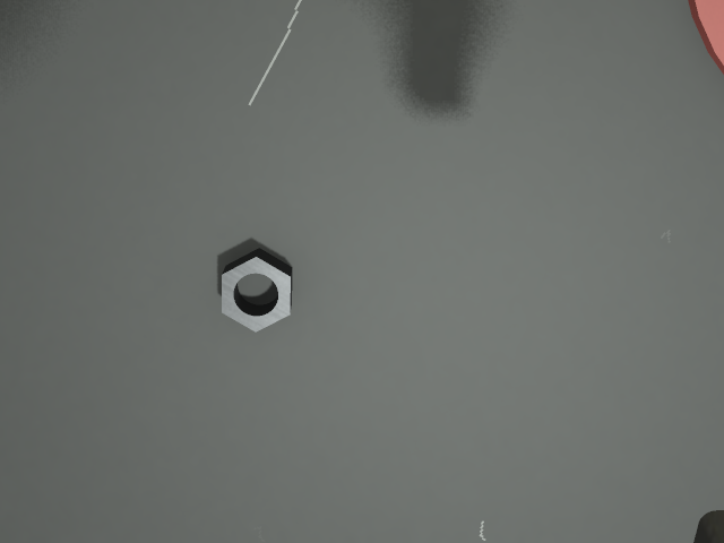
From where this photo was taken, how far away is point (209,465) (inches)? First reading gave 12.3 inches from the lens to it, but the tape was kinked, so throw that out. 9 inches
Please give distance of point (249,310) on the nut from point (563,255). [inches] 3 inches
